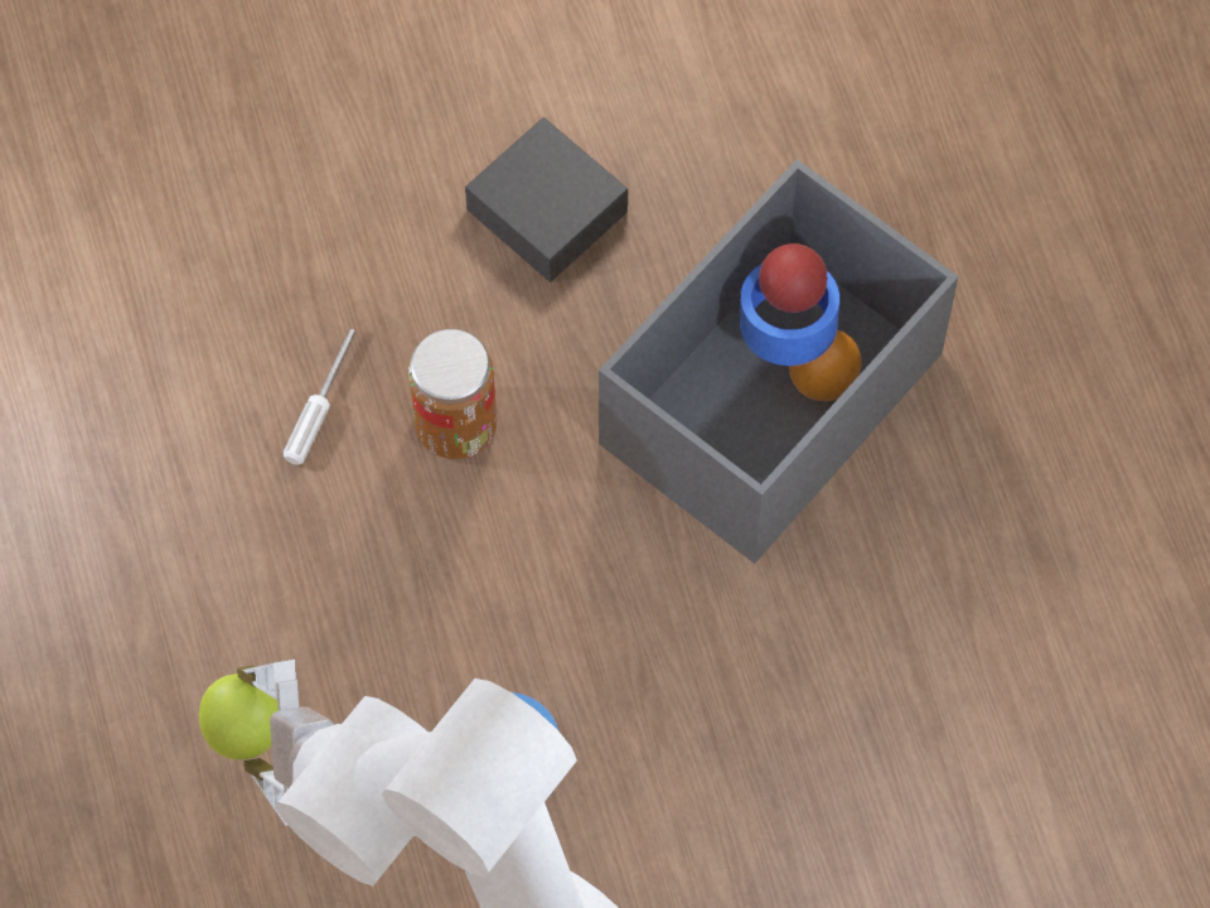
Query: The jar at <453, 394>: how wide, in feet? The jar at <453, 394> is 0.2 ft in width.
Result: 0.2 ft
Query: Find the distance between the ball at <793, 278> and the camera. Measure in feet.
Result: approximately 8 ft
